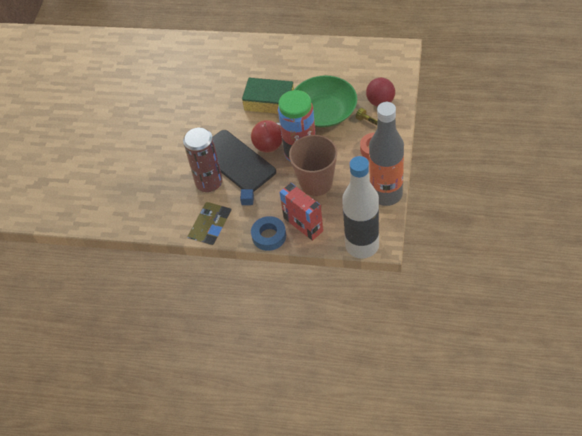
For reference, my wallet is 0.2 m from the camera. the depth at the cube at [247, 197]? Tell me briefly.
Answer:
Maybe 1.68 m.
